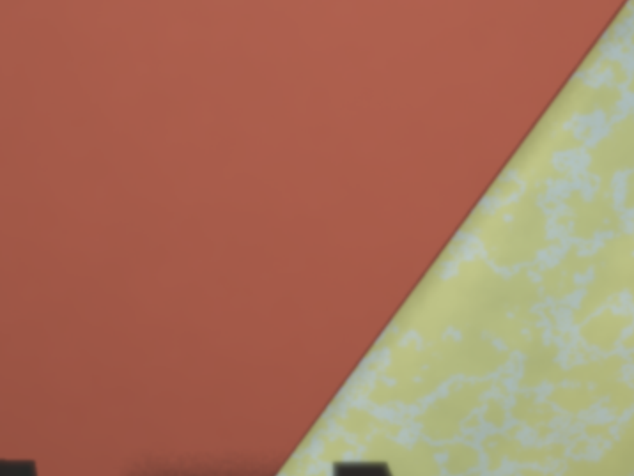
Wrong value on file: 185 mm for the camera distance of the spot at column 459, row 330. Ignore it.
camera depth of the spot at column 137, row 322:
312 mm
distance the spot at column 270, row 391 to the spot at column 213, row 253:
54 mm
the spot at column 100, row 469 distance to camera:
340 mm
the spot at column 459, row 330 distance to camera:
1233 mm
